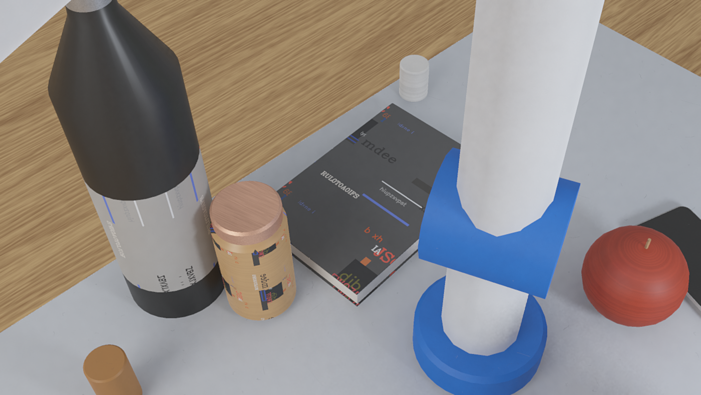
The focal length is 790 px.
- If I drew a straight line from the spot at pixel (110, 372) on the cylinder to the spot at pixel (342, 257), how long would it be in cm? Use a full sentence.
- The vector from the spot at pixel (110, 372) on the cylinder to the spot at pixel (342, 257) has a length of 21.6 centimetres.
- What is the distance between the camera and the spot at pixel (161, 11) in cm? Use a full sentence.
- The distance from the camera to the spot at pixel (161, 11) is 225.4 centimetres.
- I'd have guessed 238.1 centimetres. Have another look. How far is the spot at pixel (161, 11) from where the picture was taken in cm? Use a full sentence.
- The spot at pixel (161, 11) has a depth from the camera of 225.4 centimetres.
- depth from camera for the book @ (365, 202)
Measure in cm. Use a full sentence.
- The book @ (365, 202) is at a depth of 73.7 centimetres.
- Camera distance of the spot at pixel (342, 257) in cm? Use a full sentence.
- Seen from the camera, the spot at pixel (342, 257) lies at a depth of 69.7 centimetres.
